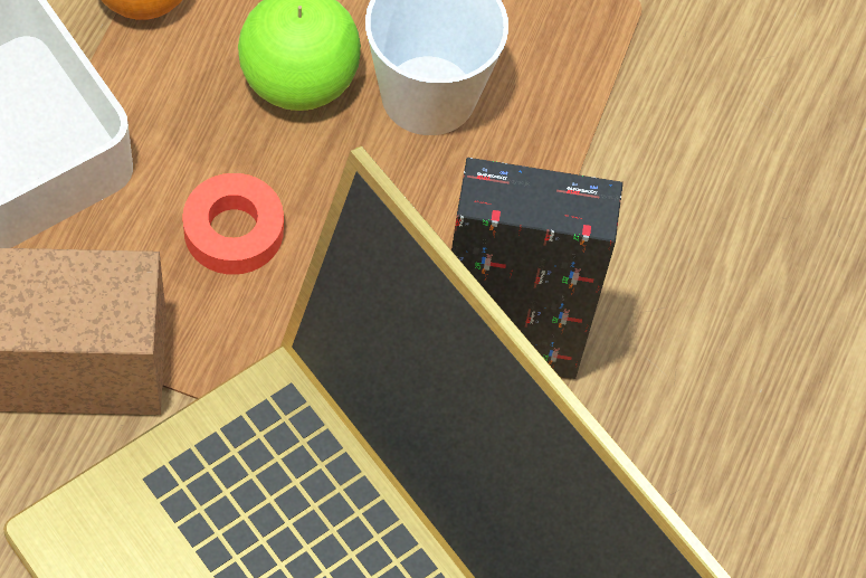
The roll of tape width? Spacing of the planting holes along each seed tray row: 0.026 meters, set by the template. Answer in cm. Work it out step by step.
Depth: about 131.6 cm
Edge pixels: (183, 224), (283, 224)
Size in pixels = 283 - 183 = 100 px
Focal length: about 2050 px
Real size = depth * size in pixels / focal length = 131.6 * 100 / 2050 = 6.4 cm
